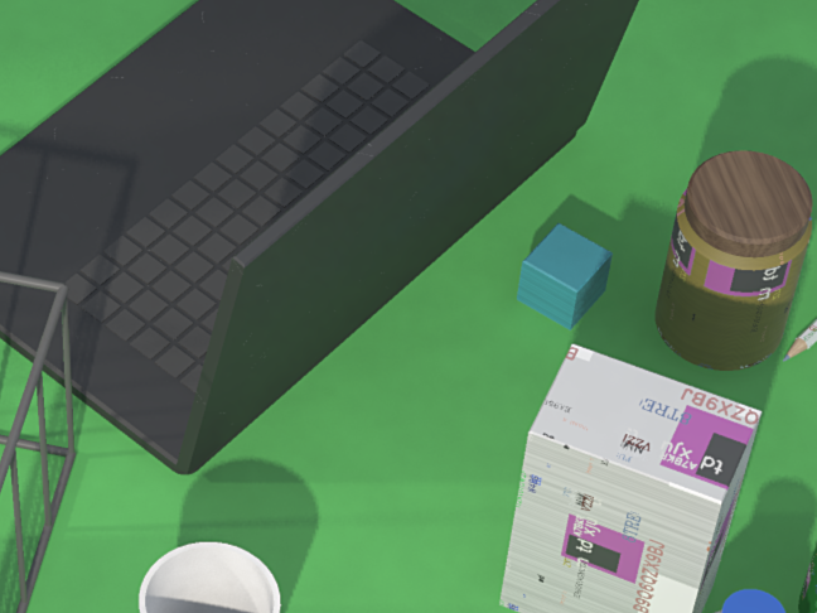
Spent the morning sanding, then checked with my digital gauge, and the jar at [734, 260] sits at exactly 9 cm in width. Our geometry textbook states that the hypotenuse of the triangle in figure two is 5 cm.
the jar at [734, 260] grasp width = 9 cm.
